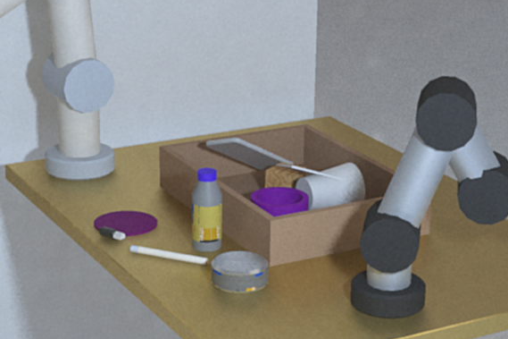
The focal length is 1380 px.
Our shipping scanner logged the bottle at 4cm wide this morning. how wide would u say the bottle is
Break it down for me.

Actual span = 4.0 cm (given)
No estimate is needed, so the answer is 4.0 cm.
